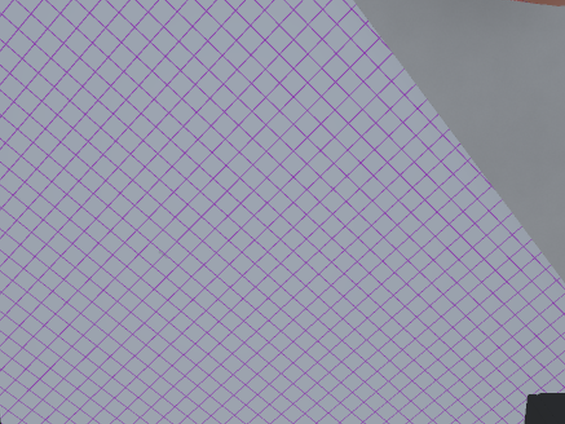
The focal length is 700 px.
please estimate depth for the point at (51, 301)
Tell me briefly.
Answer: Close to 0.32 metres.
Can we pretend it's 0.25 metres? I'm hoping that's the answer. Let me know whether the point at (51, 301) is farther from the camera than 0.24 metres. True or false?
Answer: true
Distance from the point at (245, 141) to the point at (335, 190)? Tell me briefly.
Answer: About 0.05 metres.
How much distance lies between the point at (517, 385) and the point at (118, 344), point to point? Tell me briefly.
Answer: About 0.2 metres, straight-line.
